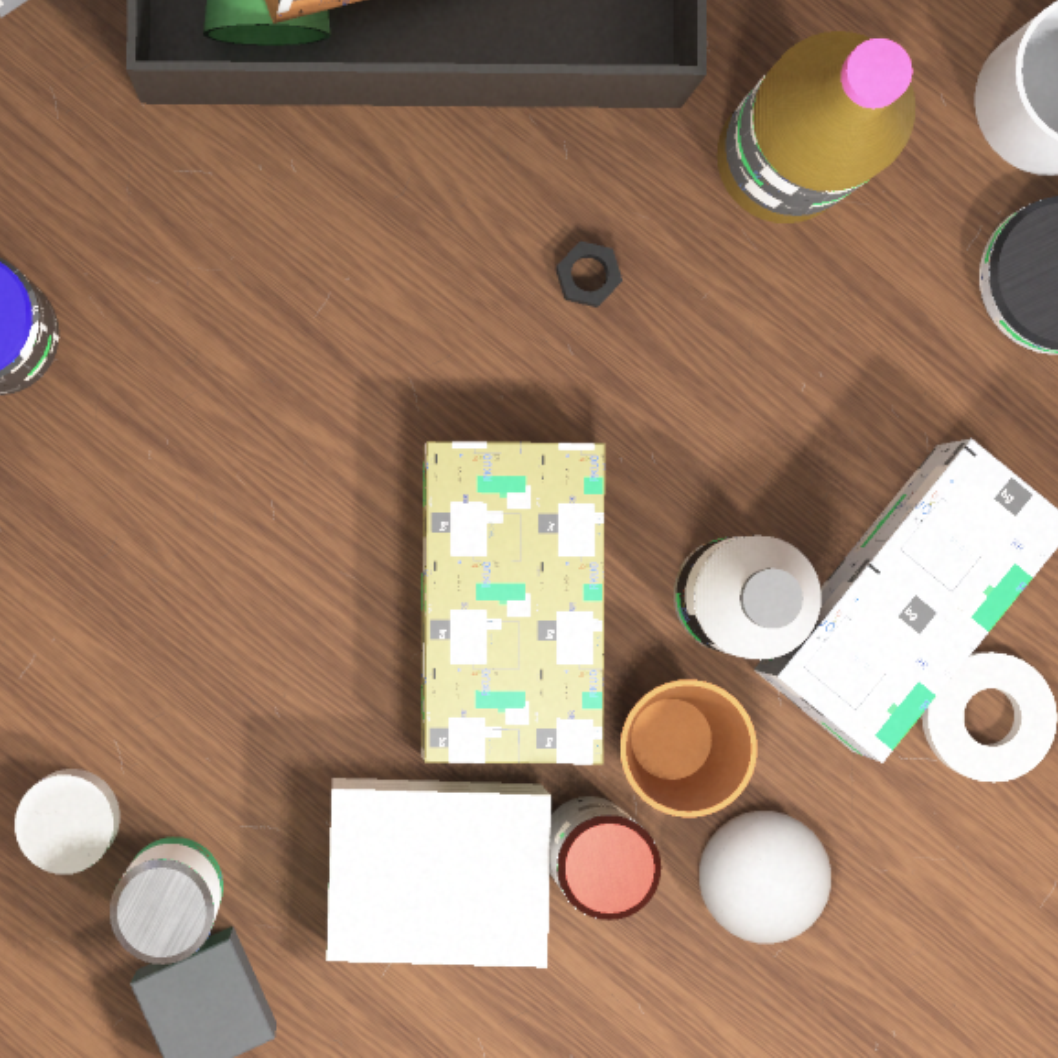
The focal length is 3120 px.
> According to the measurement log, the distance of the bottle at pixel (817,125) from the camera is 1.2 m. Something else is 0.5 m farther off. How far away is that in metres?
1.7
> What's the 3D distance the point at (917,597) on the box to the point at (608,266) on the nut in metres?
0.2
